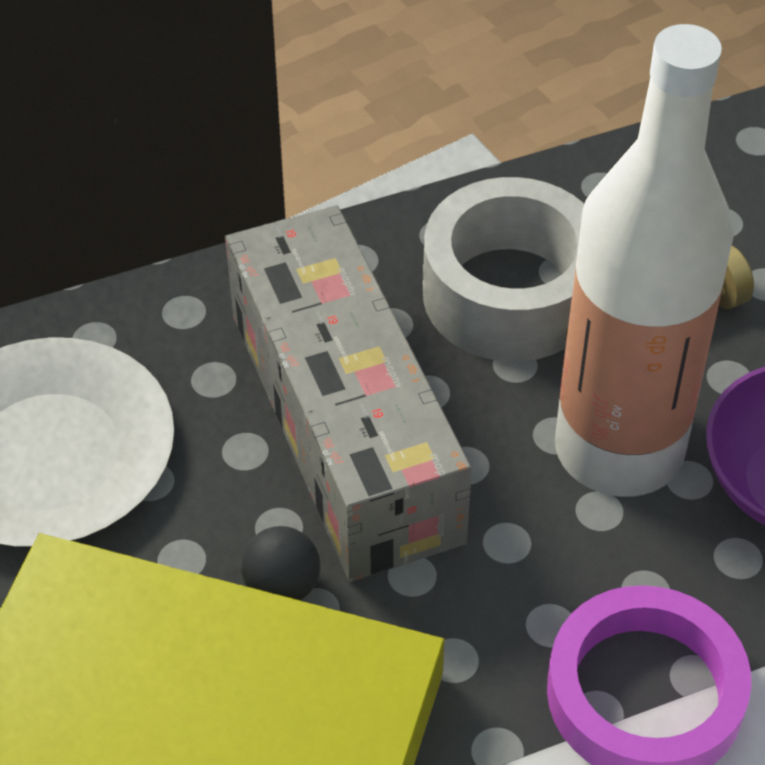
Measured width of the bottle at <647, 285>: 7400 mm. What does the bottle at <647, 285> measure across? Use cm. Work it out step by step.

7400 mm can't be right, so I'll go by the picture.
Depth ≈ 90.7 cm
Opposite edges: (578, 250), (725, 269)
Size in pixels = √((725 − 578)² + (269 − 250)²) = 148 px
Focal length ≈ 1810 px
True size = depth × size in pixels / focal length = 90.7 × 148 / 1810 = 7.4 cm
